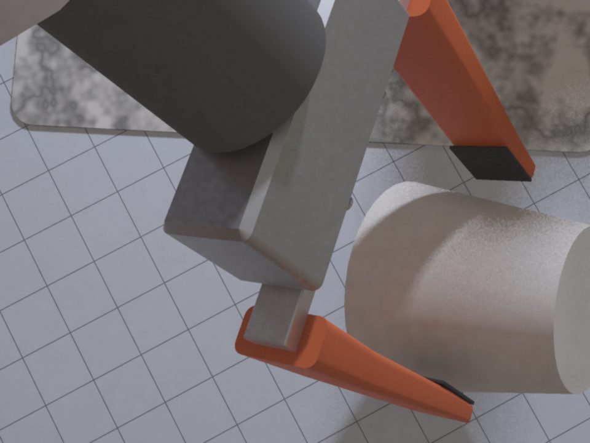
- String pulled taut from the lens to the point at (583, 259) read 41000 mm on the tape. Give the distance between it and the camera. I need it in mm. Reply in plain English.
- 41000 mm can't be right. It looks like about 312 mm.
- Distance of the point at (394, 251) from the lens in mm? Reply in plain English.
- Somewhere near 326 mm.
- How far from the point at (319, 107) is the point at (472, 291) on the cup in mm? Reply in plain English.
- Straight line: 115 mm.
